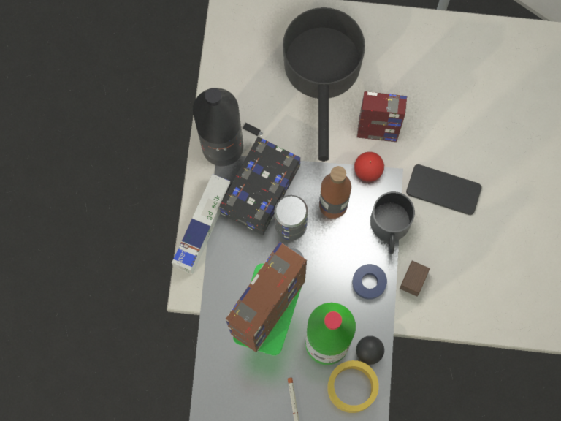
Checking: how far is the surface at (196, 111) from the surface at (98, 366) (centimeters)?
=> 128
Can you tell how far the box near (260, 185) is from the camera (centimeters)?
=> 227
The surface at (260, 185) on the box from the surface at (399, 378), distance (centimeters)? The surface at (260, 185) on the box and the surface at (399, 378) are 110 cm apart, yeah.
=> 110
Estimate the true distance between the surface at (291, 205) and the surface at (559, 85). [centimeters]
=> 66
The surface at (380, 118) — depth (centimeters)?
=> 222
